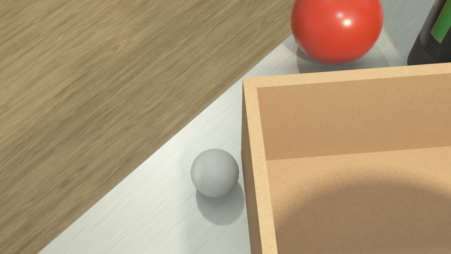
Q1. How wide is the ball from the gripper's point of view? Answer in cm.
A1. Just about 3.8 centimetres.

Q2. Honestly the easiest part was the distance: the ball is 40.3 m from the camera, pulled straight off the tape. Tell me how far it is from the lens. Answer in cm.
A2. It looks closer to 40.3 centimetres, so I'd double-check that 40.3 m.

